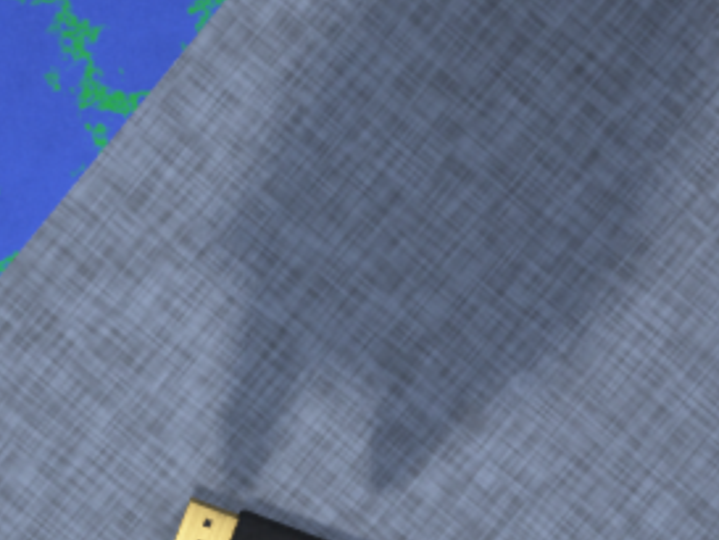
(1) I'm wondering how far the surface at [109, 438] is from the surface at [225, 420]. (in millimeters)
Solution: The distance is about 27 mm.
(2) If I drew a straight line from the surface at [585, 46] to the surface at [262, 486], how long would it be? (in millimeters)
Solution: Straight line: 127 mm.
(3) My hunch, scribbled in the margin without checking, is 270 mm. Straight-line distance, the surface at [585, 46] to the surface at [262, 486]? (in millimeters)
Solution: They're about 127 mm apart.
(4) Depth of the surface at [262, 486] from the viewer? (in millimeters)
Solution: Roughly 201 mm from the viewpoint.
